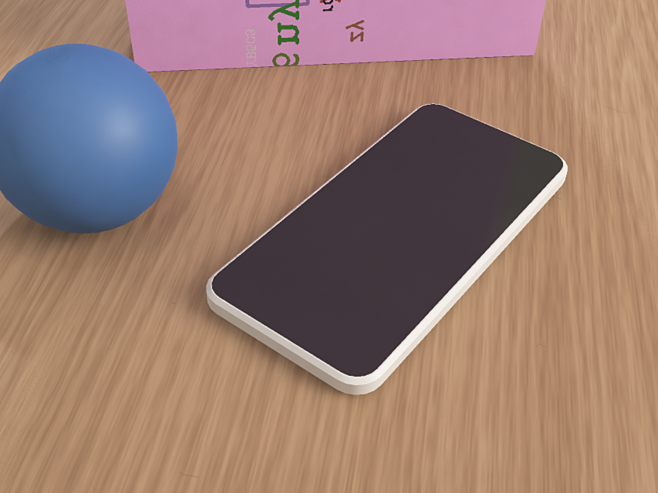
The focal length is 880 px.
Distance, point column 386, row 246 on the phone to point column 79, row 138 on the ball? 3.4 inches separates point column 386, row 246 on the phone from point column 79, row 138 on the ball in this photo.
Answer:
3.4 inches
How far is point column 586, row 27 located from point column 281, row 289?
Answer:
~7.5 inches
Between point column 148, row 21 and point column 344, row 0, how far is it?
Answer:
~2.7 inches
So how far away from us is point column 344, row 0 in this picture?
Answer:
~12 inches
